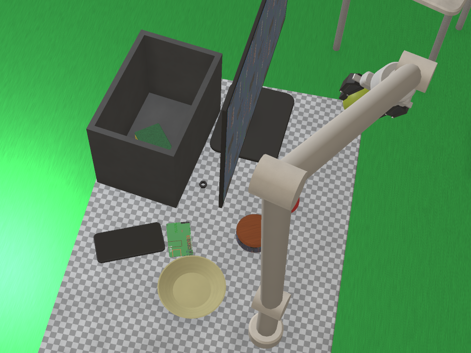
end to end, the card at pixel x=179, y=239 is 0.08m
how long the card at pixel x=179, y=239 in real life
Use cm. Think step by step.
Actual size = 8.0 cm (given)
Answer: 8.0 cm
